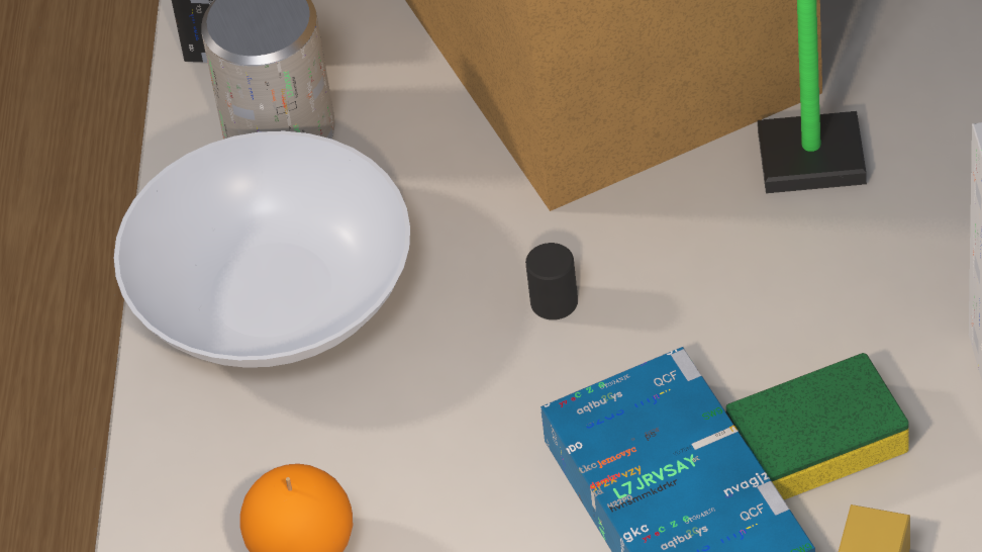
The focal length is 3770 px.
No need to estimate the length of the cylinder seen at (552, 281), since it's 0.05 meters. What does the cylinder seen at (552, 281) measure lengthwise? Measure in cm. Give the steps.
Actual size = 5.0 cm, as given
No estimate is needed, so the answer is 5.0 cm.
